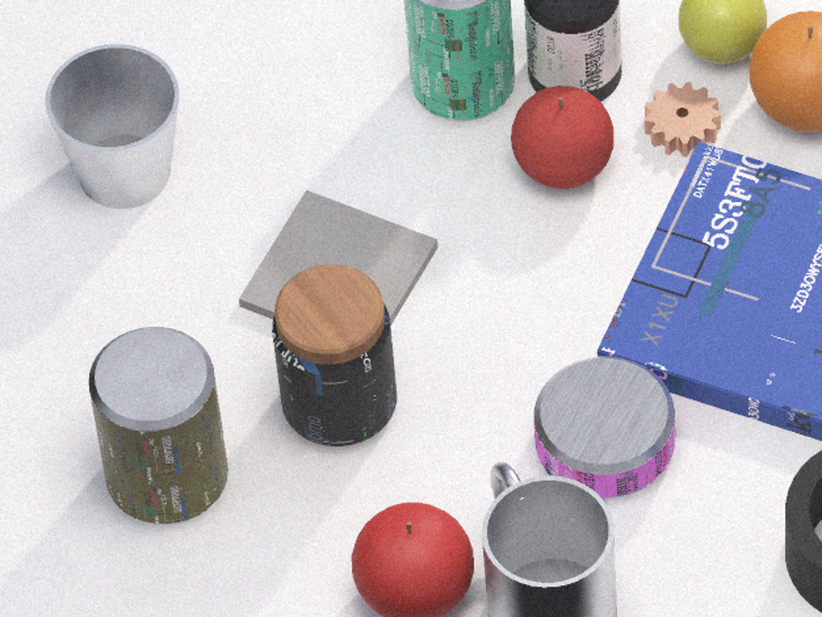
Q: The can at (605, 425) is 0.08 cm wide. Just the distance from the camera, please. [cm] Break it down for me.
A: 0.08 cm can't be right, so I'll go by the picture.
True span ≈ 8.3 cm
Opposite edges: (535, 427), (674, 427)
Span in the image = 674 - 535 = 139 px
Focal length ≈ 5440 px
Depth = focal length * true span / span in the image = 5440 * 8.3 / 139 = 324.8 cm
